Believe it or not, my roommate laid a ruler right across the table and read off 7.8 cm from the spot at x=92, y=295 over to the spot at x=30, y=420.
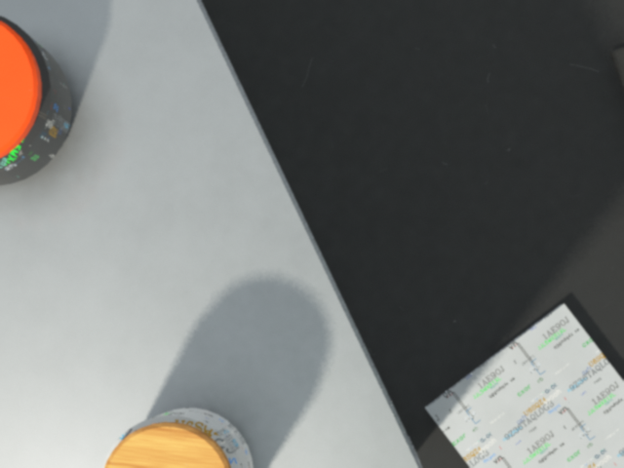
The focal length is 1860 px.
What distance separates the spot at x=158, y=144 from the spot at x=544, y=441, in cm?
56.1
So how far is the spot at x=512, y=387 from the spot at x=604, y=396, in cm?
7.4
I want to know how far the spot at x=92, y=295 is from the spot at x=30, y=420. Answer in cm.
7.8
